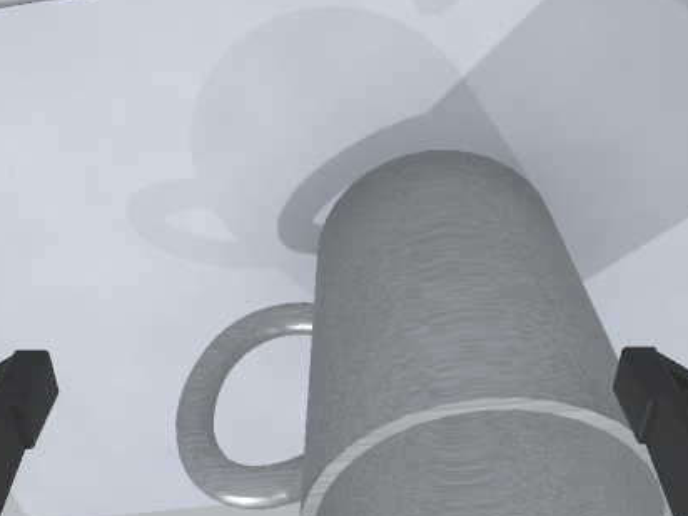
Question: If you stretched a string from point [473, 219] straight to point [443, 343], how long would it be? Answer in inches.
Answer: 2

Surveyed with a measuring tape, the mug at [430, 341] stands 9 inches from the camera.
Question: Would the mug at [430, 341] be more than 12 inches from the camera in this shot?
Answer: Nope.

